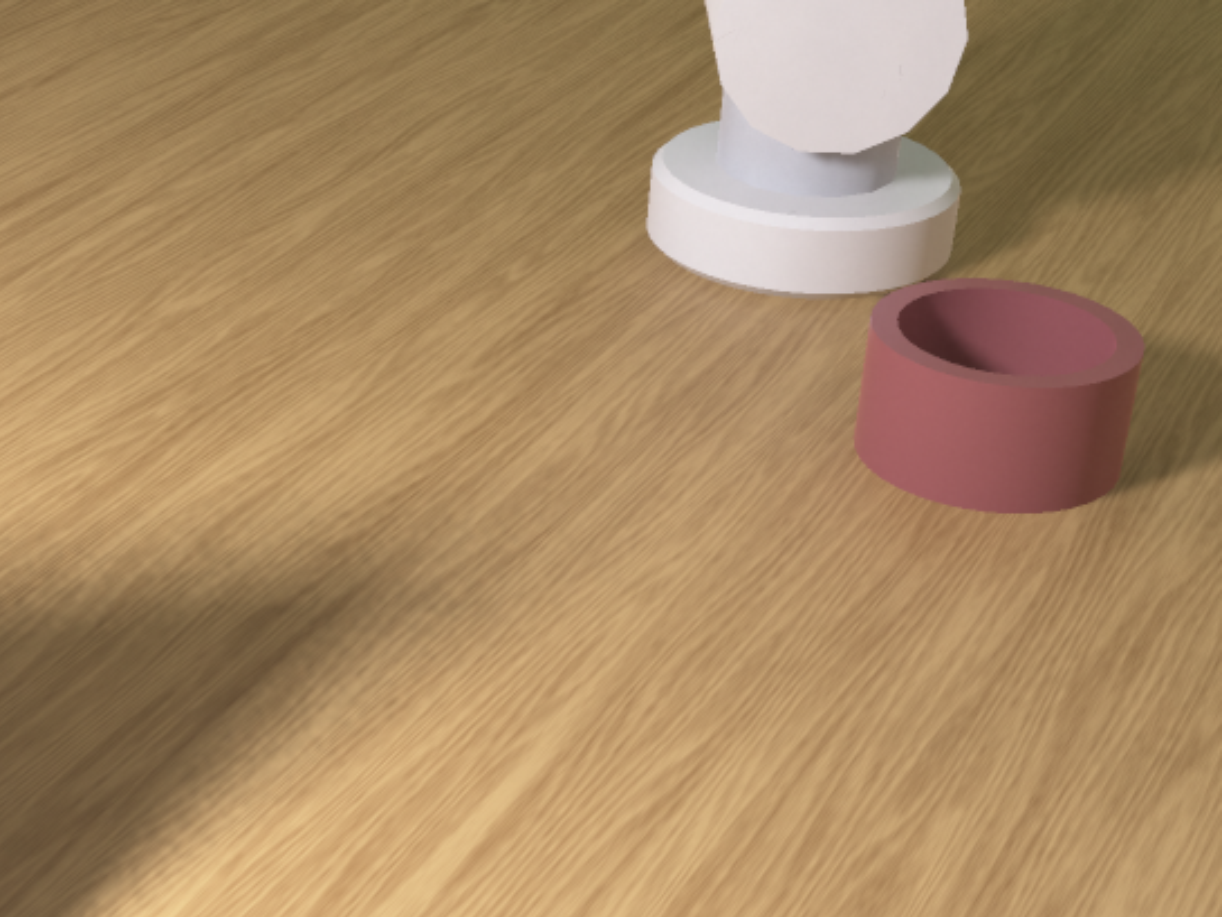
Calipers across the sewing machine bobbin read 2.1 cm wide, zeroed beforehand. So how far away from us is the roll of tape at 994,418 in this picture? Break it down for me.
Real size ≈ 9.2 cm
Endpoints: (864, 376), (1130, 415)
Size in the image = √((1130 − 864)² + (415 − 376)²) = 269 px
Focal length ≈ 2690 px
Distance from the camera = focal length × real size / size in the image = 2690 × 9.2 / 269 = 92.0 cm
